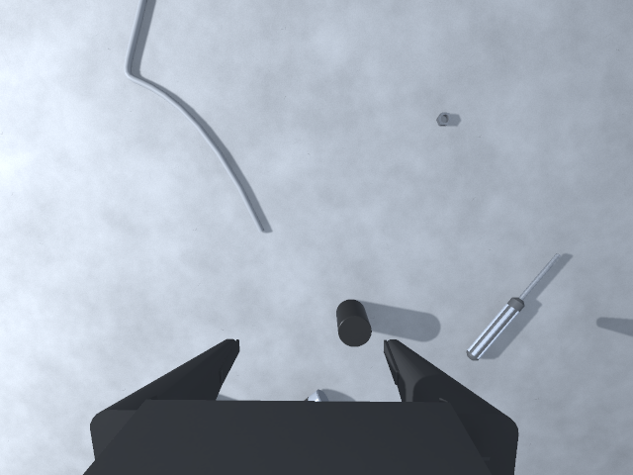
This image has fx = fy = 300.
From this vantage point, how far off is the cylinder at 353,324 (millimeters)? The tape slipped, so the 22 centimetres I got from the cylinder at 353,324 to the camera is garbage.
Close to 243 millimetres.
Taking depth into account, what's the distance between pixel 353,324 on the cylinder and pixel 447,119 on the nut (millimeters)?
I get 186 millimetres.
